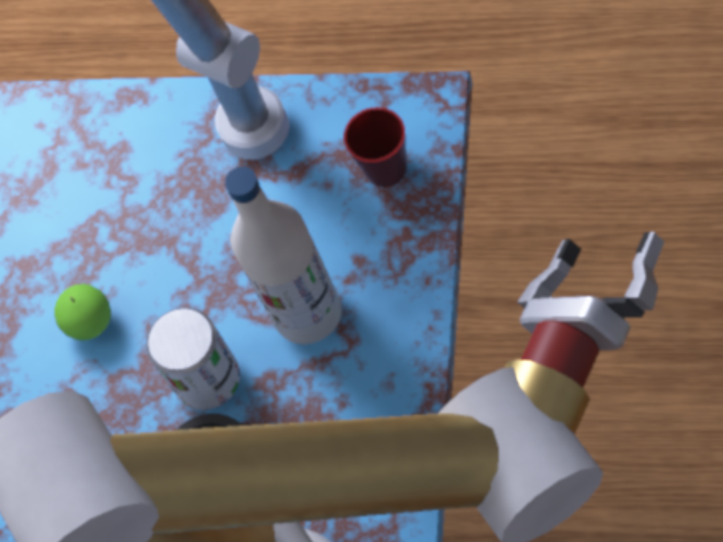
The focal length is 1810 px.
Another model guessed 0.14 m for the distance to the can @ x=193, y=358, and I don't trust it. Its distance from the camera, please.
1.82 m

